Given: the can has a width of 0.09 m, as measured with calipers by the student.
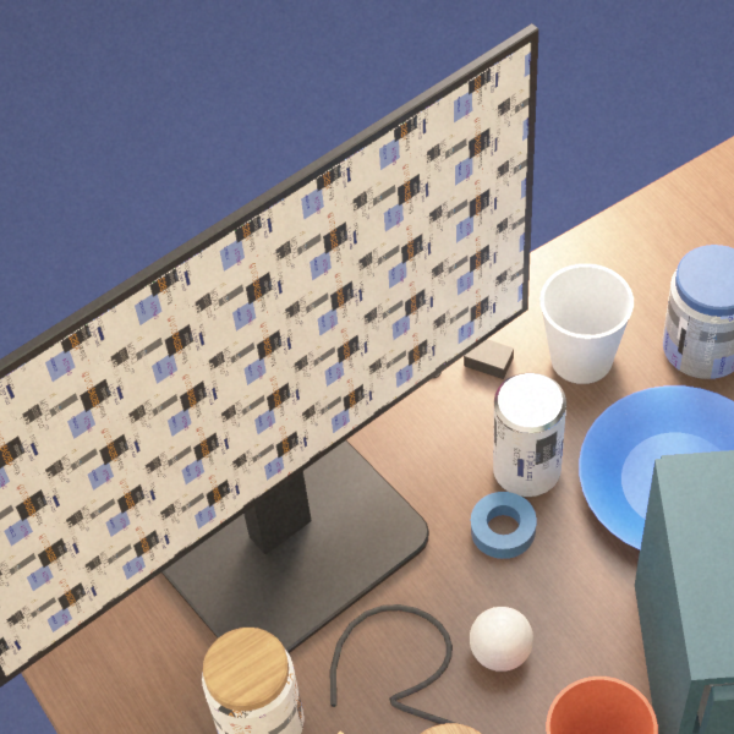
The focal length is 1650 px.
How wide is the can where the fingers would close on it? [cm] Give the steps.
Actual size ≈ 9.0 cm, as given
Answer: 9.0 cm
